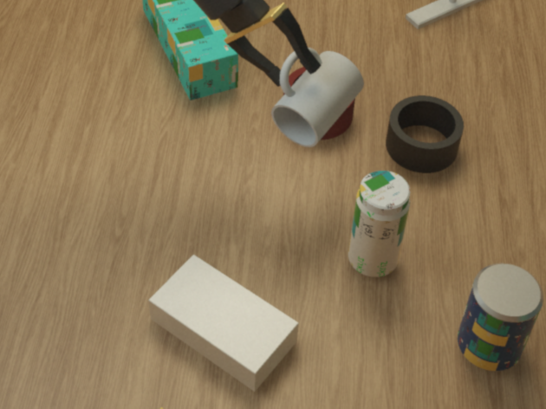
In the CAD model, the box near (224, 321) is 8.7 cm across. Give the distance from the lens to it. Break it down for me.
Actual size = 8.7 cm (as stated)
Opposite edges: (199, 353), (245, 288)
Size in the image = sqrt((245 - 199)^2 + (353 - 288)^2) = 80 px
Focal length ≈ 980 px
Depth = focal length * actual size / size in the image = 980 * 8.7 / 80 = 106.6 cm
